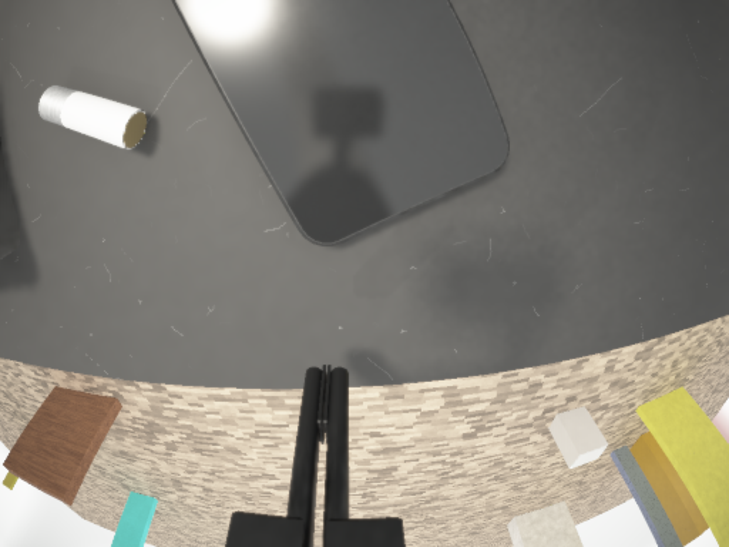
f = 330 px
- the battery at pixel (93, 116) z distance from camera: 0.07 metres
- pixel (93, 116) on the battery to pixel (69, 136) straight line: 0.03 metres
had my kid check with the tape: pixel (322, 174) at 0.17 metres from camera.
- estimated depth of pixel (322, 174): 0.17 metres
